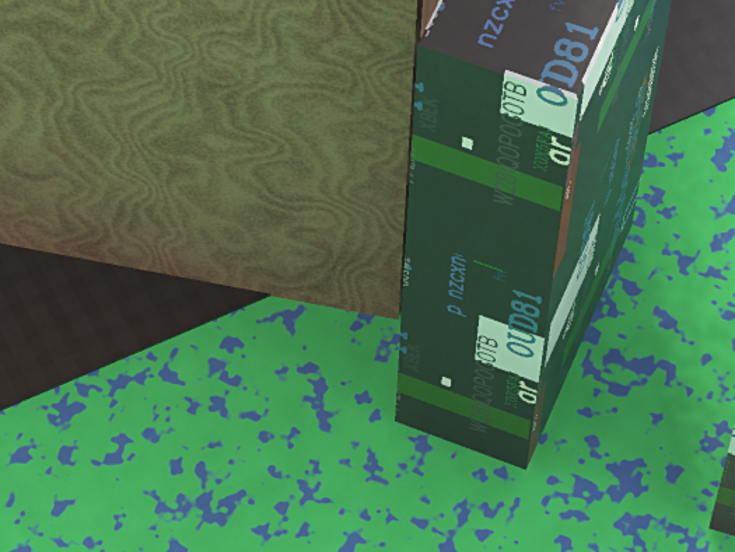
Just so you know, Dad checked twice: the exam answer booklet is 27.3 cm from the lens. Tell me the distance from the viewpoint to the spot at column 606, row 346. 85.7 cm
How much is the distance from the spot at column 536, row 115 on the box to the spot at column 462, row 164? 3.4 cm
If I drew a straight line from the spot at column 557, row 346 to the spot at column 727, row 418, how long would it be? 6.5 cm
